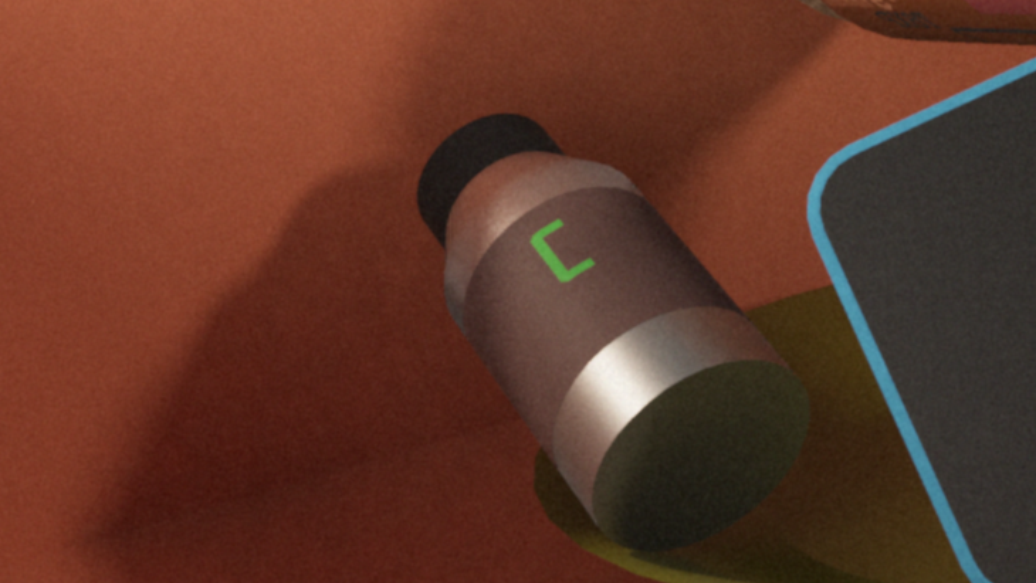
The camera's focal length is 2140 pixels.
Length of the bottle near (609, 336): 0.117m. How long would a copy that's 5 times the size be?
It works out to 0.585m.
